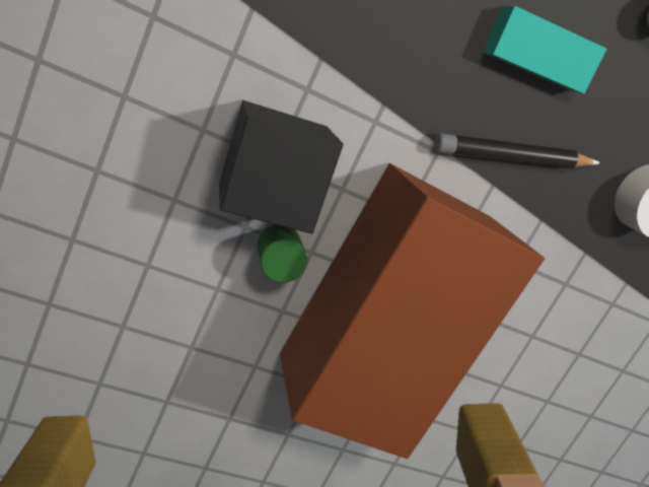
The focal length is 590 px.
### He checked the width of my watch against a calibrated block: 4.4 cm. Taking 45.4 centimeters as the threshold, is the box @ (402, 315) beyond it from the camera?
No.

